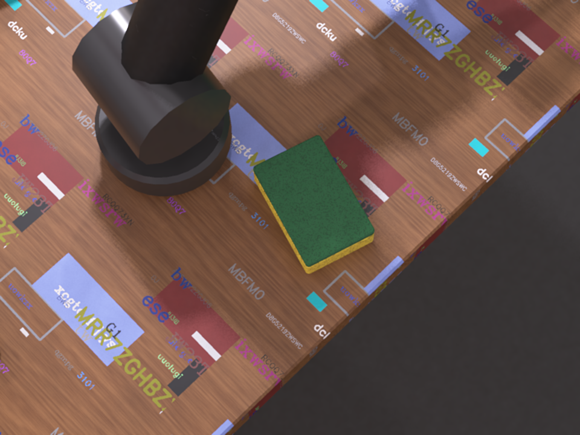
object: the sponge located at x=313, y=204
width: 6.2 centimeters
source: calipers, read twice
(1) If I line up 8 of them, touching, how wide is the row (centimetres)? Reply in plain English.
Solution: It works out to 49.6 centimeters.
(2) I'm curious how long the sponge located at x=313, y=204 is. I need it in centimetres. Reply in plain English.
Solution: The span of the sponge located at x=313, y=204 along its longest direction is 9.4 centimeters.
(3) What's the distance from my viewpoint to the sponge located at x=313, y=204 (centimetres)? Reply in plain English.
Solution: The sponge located at x=313, y=204 is at a depth of 95.4 centimeters.
